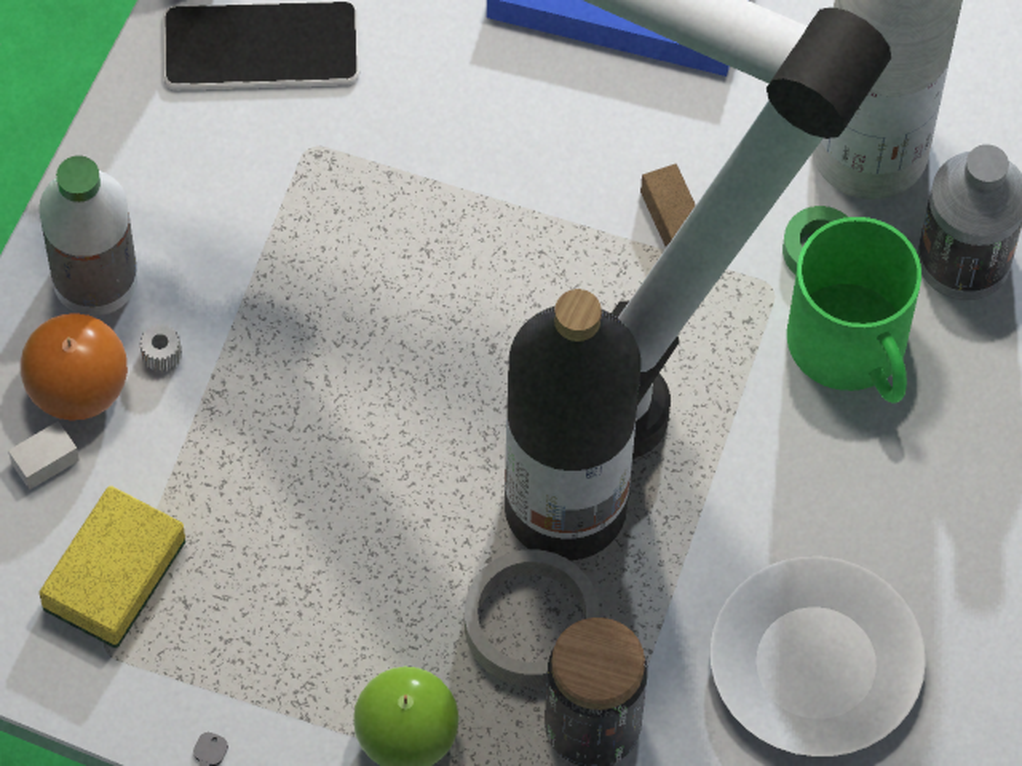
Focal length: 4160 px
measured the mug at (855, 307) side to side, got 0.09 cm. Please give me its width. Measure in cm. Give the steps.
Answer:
0.09 cm can't be right, so I'll go by the picture.
Depth ≈ 293.9 cm
Opposite edges: (793, 298), (913, 314)
Span in the image = √((913 - 793)² + (314 - 298)²) = 121 px
True span = depth · span in the image / focal length = 293.9 · 121 / 4160 = 8.5 cm
